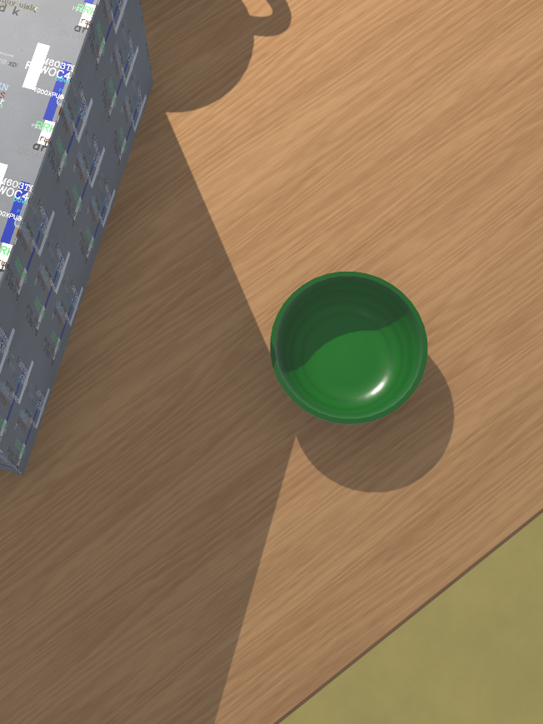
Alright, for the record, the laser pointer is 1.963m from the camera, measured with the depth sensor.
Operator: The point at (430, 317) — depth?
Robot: 0.884m
